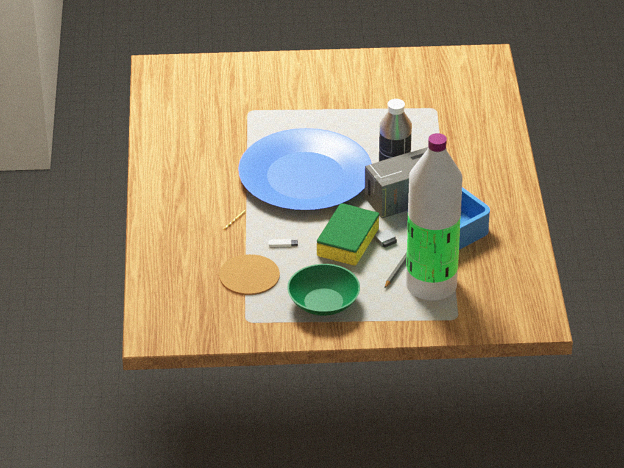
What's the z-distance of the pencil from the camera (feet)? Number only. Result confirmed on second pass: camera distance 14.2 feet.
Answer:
14.2
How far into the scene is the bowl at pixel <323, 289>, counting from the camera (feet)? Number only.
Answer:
14.1
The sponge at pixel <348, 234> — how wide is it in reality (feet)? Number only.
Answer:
0.3
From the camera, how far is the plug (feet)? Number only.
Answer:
14.4
